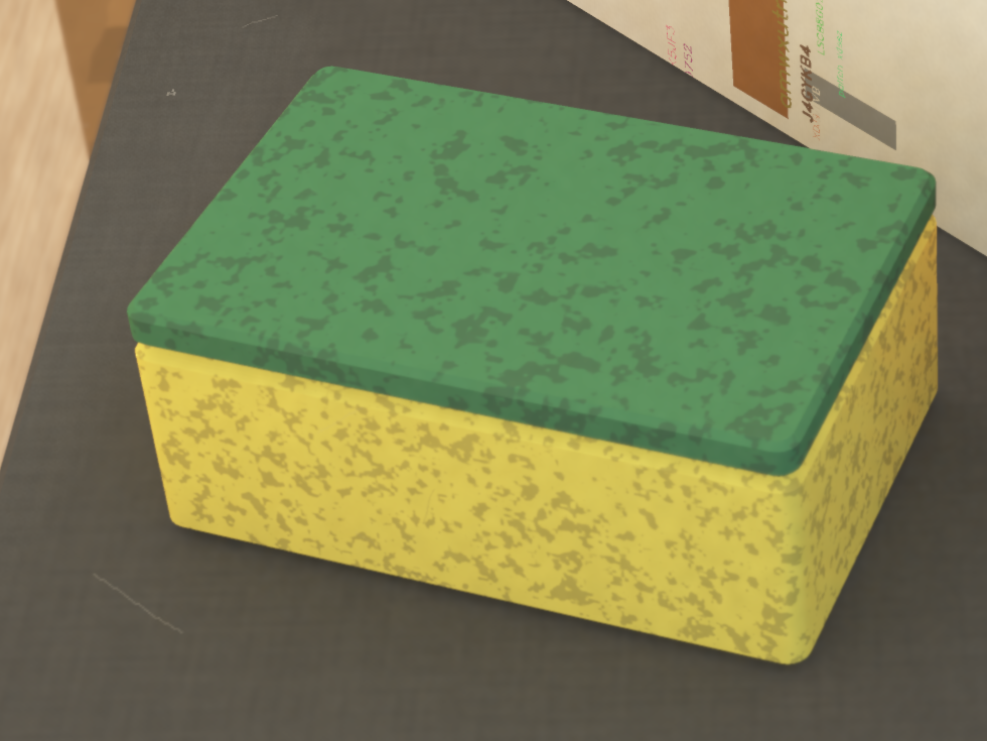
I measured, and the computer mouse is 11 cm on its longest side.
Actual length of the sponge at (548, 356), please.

10.9 cm

